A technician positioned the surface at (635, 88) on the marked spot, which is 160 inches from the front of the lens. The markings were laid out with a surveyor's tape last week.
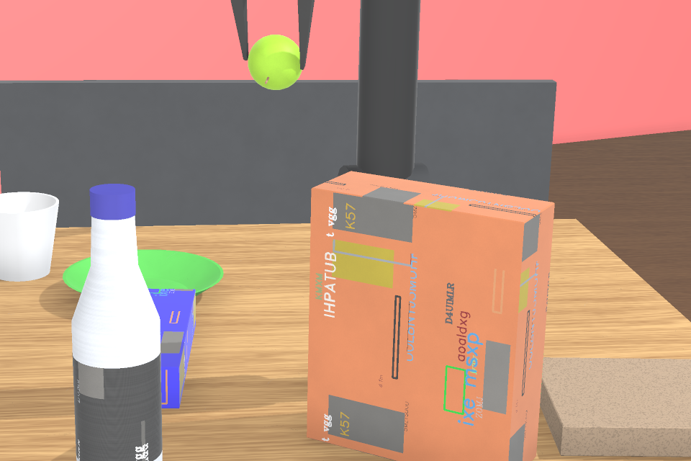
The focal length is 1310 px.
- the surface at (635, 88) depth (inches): 160
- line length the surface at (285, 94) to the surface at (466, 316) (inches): 25
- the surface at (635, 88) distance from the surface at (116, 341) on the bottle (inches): 141
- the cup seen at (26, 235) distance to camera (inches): 40
